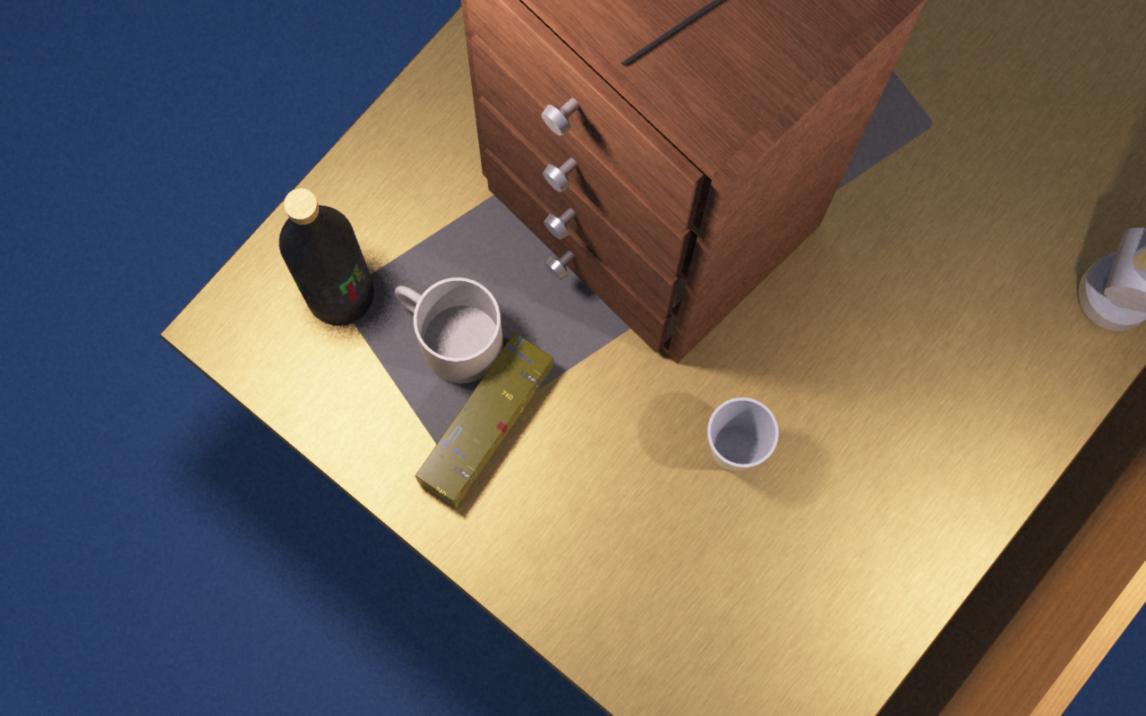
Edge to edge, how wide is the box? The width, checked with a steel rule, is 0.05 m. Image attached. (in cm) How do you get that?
Actual size ~ 5.0 cm (your figure)
So the width is 5.0 cm.
